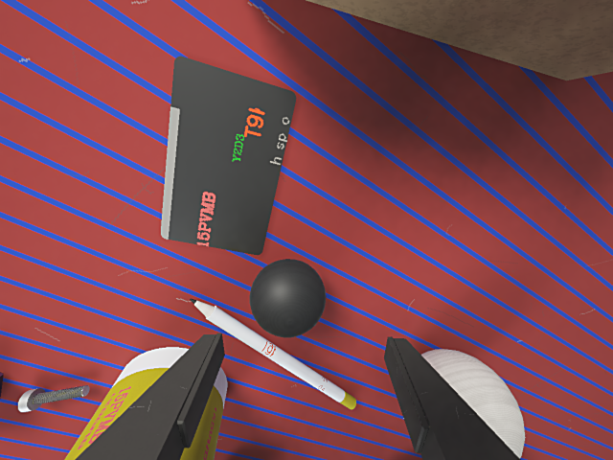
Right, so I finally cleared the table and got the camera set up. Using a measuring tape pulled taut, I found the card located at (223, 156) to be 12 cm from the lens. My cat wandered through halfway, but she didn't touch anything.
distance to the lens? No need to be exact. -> 12 cm
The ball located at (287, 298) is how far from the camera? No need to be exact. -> 11 cm
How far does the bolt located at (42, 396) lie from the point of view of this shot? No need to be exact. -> 15 cm
